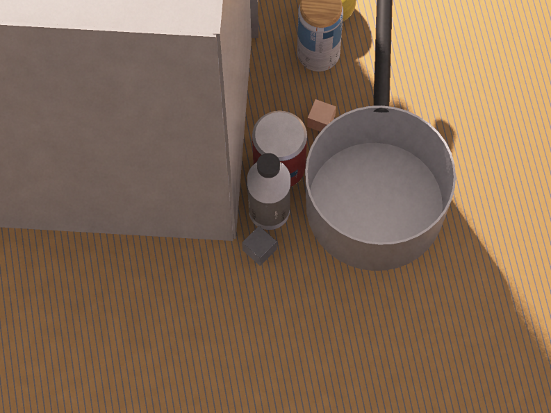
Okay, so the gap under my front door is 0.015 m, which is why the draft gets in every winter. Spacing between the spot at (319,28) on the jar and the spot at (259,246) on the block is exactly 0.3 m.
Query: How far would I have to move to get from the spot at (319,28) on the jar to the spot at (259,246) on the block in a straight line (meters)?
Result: 0.3 m.
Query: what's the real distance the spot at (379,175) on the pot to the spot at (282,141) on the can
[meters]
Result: 0.17 m.
